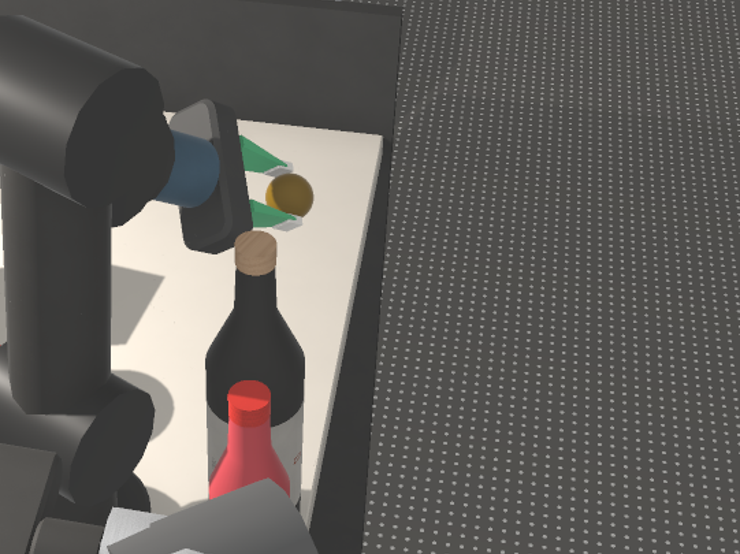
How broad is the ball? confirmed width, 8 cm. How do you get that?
Real size = 8.0 cm, as given
Answer: 8.0 cm
